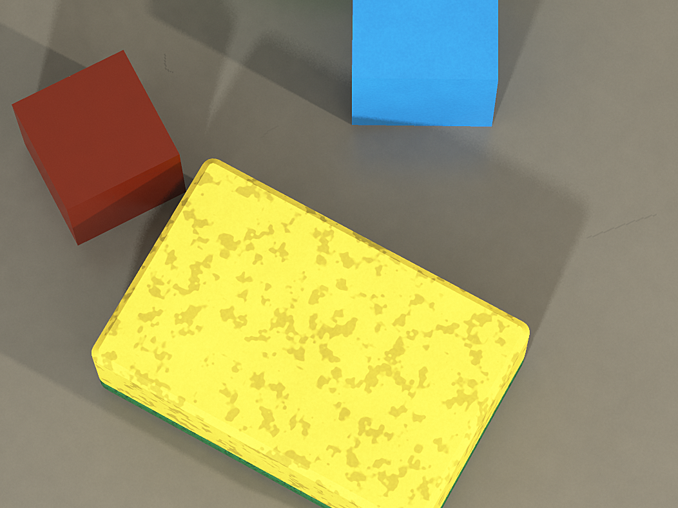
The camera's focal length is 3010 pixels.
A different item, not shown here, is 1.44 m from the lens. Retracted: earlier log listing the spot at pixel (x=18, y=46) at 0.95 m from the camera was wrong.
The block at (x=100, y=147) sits 0.81 m from the camera.
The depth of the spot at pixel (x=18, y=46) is 0.854 m.
